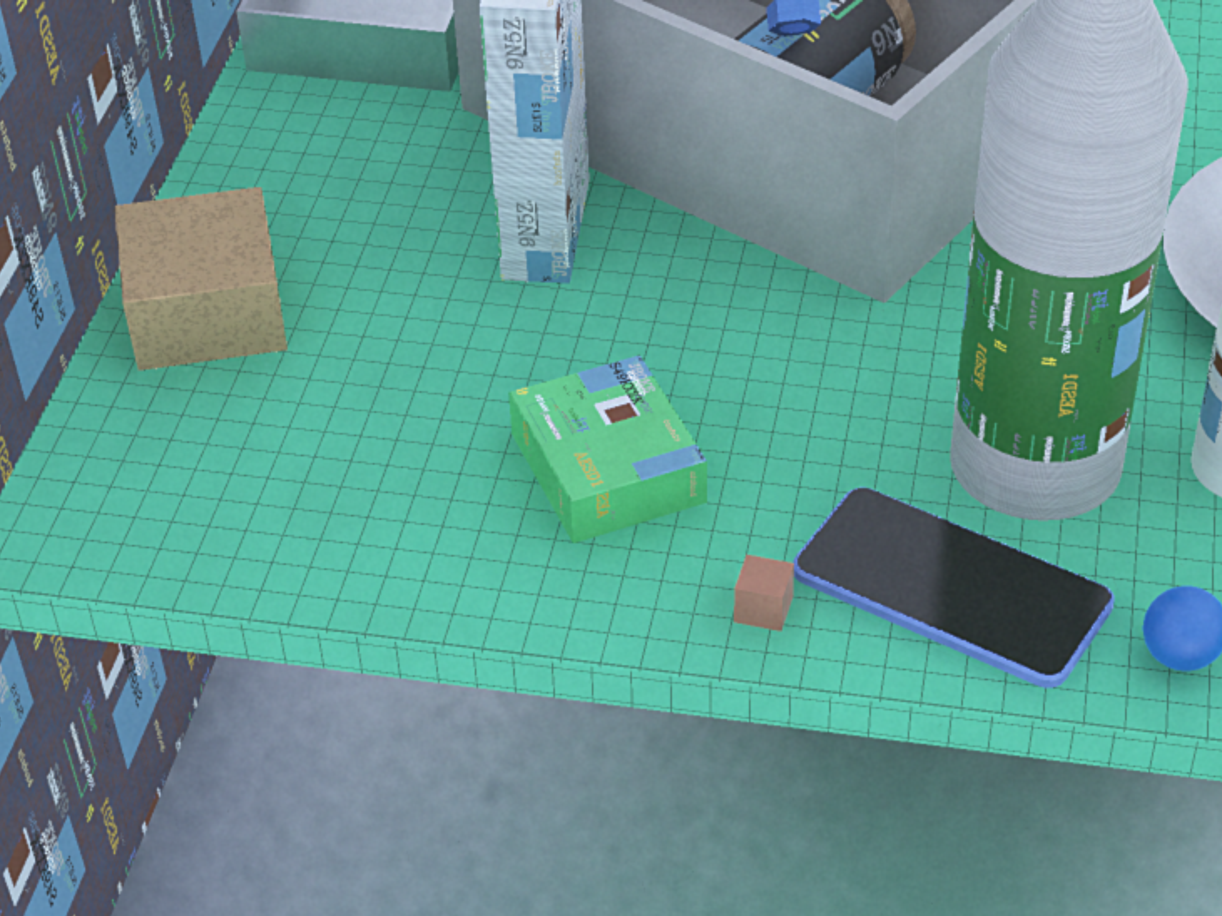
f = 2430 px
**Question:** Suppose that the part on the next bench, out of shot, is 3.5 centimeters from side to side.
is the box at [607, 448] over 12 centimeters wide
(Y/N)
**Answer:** N

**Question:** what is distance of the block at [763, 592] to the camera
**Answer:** 114 centimeters

